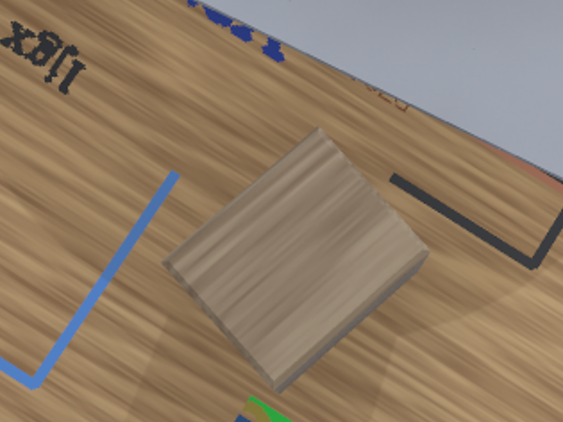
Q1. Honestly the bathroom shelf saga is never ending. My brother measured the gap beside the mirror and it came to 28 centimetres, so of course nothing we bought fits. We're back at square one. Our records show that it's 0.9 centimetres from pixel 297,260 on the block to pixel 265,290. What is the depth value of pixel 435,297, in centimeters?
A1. 28.8 centimetres

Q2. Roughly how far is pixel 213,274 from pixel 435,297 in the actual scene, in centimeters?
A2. 6.3 centimetres

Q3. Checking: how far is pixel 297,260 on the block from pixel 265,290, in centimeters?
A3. 0.9 centimetres

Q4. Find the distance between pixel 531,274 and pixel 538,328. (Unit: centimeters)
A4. 1.3 centimetres

